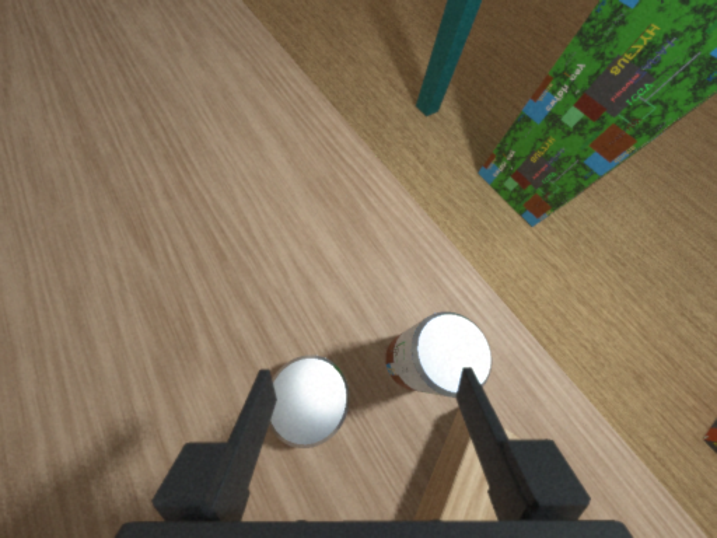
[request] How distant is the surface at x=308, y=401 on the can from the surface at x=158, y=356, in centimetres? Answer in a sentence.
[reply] Taking depth into account, the surface at x=308, y=401 on the can and the surface at x=158, y=356 are 18.4 centimetres apart.
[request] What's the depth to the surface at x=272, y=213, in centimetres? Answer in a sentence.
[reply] The camera sees the surface at x=272, y=213 at a depth of 37.6 centimetres.
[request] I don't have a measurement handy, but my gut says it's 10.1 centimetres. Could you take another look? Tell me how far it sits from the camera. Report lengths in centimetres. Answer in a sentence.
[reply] Along the camera's viewing axis, the surface at x=272, y=213 is 37.6 centimetres out.
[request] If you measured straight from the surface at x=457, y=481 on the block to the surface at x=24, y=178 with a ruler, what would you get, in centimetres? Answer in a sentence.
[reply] Measured in 3D, the distance from the surface at x=457, y=481 on the block to the surface at x=24, y=178 is 66.4 centimetres.
